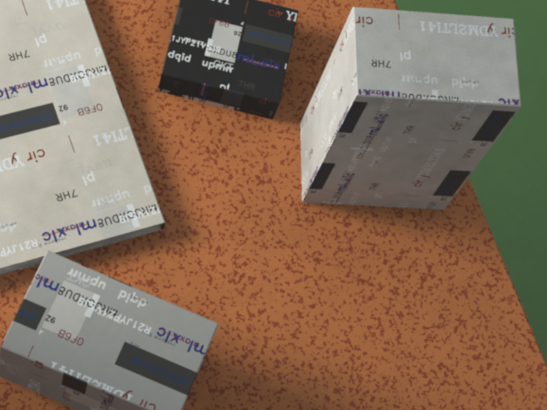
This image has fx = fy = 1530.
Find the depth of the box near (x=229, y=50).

roughly 107.3 cm

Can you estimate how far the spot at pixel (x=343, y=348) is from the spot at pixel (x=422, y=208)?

roughly 12.2 cm

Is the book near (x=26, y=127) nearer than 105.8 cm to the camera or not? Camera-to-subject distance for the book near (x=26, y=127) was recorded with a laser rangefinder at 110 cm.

no

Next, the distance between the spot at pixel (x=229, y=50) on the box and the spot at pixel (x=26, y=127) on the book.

roughly 16 cm

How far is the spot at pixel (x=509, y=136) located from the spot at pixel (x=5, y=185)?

roughly 120 cm

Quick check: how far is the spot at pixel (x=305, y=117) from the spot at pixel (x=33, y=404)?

roughly 29.1 cm

